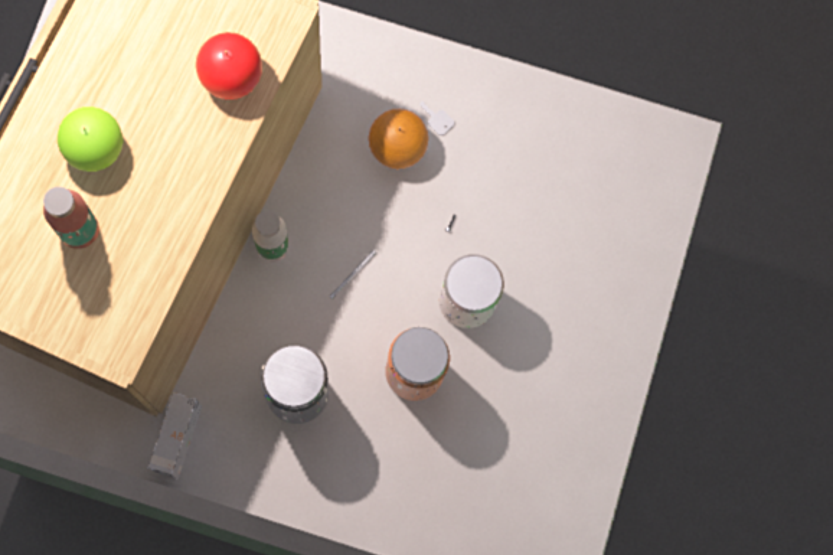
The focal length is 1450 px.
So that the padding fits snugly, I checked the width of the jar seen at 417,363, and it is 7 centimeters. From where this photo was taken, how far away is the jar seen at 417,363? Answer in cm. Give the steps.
Real size ≈ 7.0 cm, as given
Opposite edges: (390, 350), (443, 376)
Size in the image = √((443 - 390)² + (376 - 350)²) = 59 px
Depth = focal length · real size / size in the image = 1450 · 7.0 / 59 = 172.0 cm
